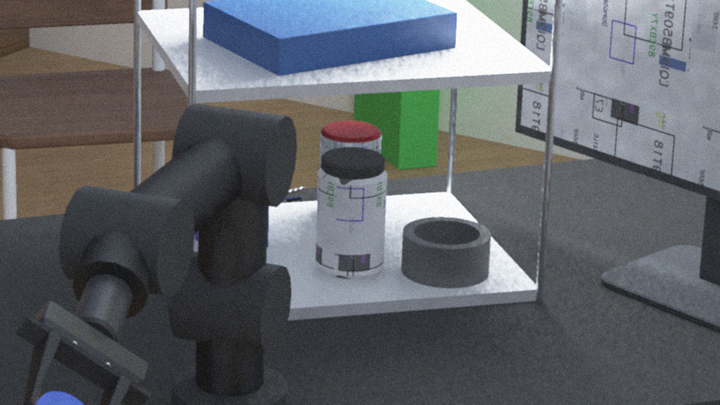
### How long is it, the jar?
It's about 0.5 feet long.

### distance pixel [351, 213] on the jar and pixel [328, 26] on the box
That's roughly 0.7 feet.

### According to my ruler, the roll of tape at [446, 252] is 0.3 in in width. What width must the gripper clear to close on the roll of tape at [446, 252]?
It looks closer to 0.3 feet, so I'd double-check that 0.3 in.

